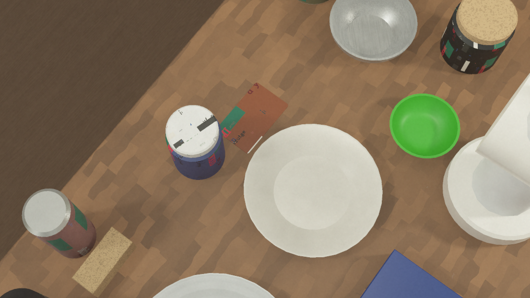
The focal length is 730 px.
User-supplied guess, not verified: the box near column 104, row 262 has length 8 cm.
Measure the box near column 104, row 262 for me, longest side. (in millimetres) Around 74 millimetres long.
